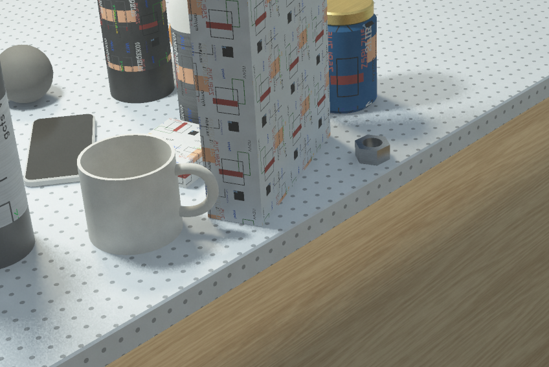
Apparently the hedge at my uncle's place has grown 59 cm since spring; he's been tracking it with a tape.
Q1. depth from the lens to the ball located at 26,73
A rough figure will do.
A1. The camera sees the ball located at 26,73 at a depth of 114 cm.

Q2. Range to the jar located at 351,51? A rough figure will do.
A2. The range from the camera to the jar located at 351,51 is 108 cm.

